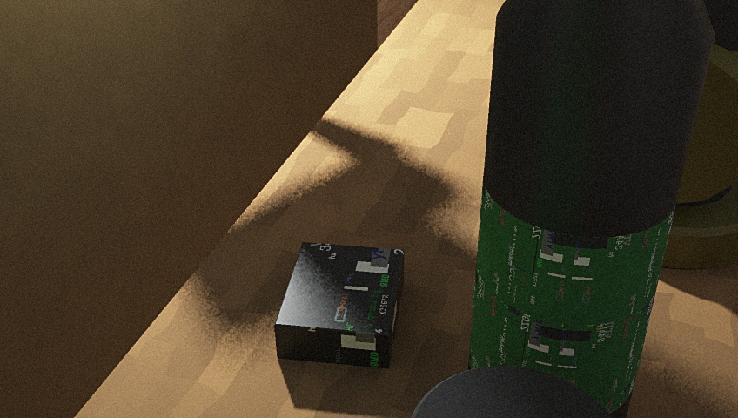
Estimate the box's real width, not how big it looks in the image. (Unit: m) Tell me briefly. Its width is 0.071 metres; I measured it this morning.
0.071 metres
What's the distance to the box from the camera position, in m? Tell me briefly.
Depth: 0.522 metres.
